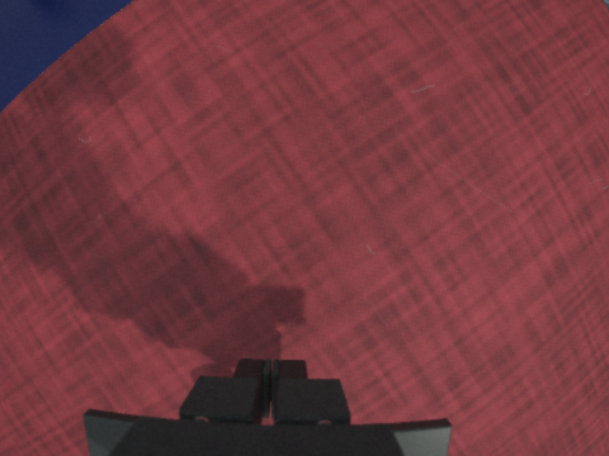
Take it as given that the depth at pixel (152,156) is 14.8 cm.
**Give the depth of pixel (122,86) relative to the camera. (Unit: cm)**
~14.7 cm

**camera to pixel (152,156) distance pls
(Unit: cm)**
14.8 cm

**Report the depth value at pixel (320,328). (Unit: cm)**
~15 cm

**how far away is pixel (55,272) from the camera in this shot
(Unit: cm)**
~14.8 cm

